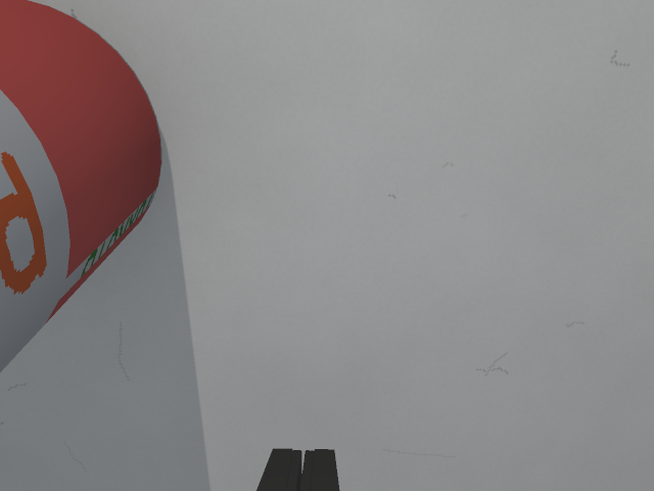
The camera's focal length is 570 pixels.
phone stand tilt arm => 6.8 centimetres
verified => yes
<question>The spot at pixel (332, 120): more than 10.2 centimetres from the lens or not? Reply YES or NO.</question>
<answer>YES.</answer>
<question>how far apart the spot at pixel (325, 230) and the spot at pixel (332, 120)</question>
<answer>2.5 centimetres.</answer>
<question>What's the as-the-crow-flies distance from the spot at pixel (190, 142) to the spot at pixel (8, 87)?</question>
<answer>5 centimetres.</answer>
